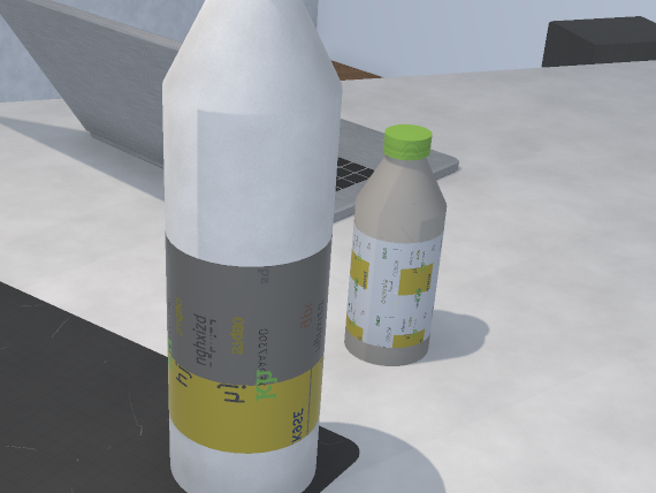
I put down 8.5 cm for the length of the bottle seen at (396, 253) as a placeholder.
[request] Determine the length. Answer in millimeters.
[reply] 164 mm, roughly.
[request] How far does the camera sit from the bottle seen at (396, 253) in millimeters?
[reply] Approximately 687 mm.
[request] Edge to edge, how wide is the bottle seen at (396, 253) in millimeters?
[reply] 59 mm, roughly.
